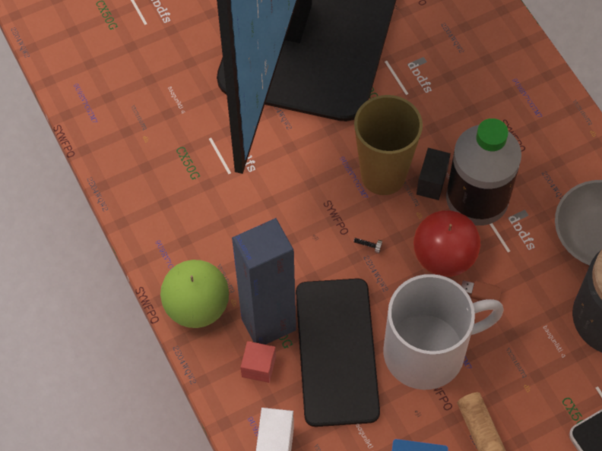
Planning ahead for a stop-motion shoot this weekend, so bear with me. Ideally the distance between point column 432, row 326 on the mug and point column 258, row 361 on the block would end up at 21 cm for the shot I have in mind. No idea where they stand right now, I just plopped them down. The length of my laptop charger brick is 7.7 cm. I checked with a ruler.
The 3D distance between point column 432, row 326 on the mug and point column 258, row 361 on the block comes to 18 cm.
